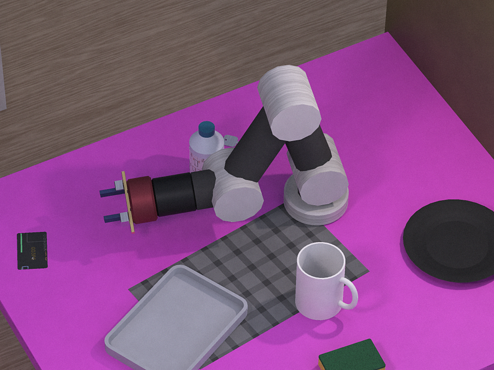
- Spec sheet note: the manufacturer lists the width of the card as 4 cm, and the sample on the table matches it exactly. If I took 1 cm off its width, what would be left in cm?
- 3 cm.
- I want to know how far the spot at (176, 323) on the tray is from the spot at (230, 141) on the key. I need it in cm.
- 34 cm.
